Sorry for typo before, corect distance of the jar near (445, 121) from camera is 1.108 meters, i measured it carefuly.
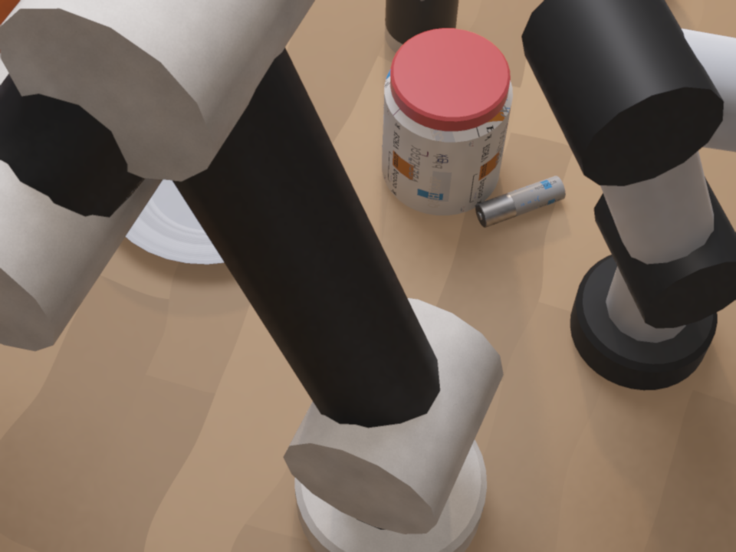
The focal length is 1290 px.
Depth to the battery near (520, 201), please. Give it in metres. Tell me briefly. 1.215 meters.
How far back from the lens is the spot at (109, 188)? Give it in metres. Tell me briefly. 0.686 meters from the camera.
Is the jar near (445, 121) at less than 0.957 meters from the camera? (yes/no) no
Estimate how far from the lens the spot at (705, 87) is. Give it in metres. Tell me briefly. That's 0.77 meters.
